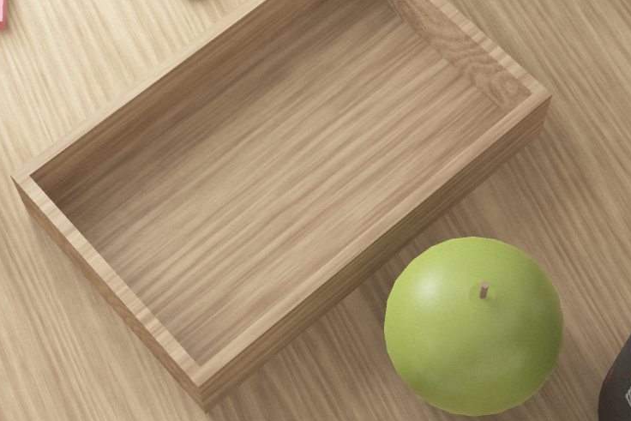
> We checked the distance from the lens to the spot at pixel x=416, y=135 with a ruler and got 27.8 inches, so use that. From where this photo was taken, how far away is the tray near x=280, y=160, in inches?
27.6 inches
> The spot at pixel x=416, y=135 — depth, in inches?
27.8 inches
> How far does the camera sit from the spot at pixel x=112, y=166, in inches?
27.5 inches
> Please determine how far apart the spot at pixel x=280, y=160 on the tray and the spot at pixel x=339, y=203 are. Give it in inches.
1.5 inches
